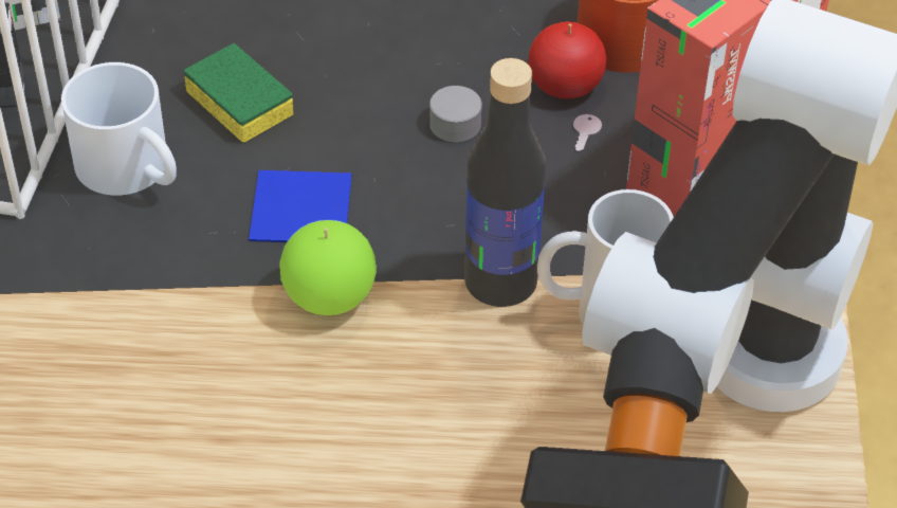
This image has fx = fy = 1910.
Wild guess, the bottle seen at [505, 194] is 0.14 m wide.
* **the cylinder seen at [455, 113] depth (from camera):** 1.65 m
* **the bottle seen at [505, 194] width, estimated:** 0.06 m
